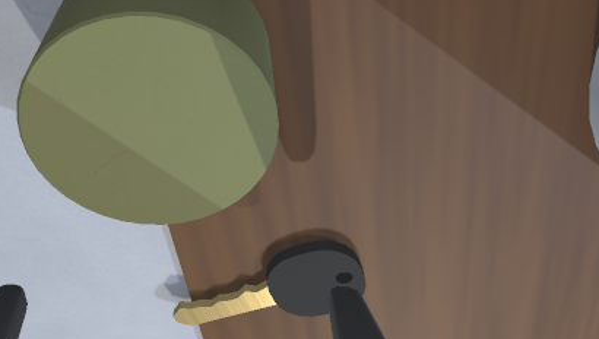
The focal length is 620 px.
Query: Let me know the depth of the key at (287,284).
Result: The key at (287,284) sits about 15.2 centimetres away.
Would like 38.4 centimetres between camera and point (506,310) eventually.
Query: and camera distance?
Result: 17 centimetres or so.
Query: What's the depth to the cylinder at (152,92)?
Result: 9.1 centimetres or so.
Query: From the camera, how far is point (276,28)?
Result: Point (276,28) sits about 11.2 centimetres away.
